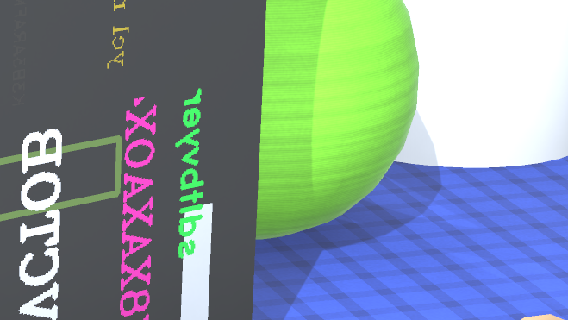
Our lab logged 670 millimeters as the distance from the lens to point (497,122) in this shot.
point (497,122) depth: 670 millimeters
